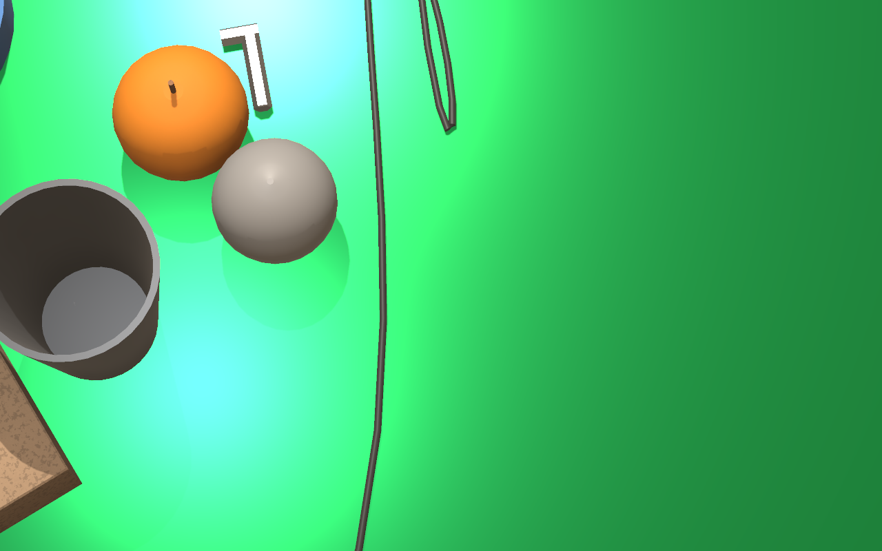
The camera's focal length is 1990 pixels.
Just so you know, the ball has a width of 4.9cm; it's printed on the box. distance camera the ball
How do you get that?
True span = 4.9 cm (as stated)
Edge pixels: (216, 220), (333, 181)
Span in pixels = sqrt((333 - 216)^2 + (220 - 181)^2) = 123 px
Depth = focal length * true span / span in pixels = 1990 * 4.9 / 123 = 79.3 cm
